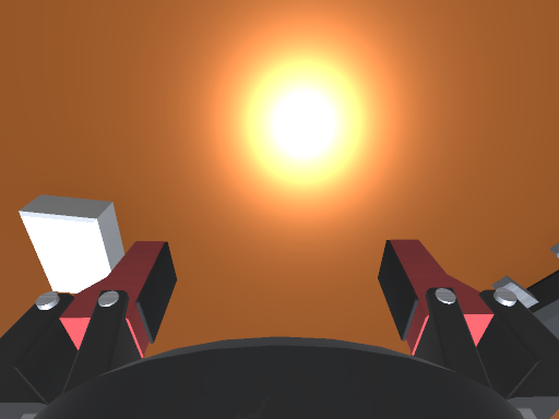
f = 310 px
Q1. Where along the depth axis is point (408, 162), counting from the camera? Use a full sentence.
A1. Seen from the camera, point (408, 162) lies at a depth of 9.6 centimetres.

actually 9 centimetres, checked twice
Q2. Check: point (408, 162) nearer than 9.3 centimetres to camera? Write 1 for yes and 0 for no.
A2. 1

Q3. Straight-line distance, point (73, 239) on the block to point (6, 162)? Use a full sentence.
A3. As the crow flies, point (73, 239) on the block to point (6, 162) is 3.1 centimetres.

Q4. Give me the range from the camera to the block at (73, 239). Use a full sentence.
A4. The block at (73, 239) sits 9.5 centimetres from the camera.

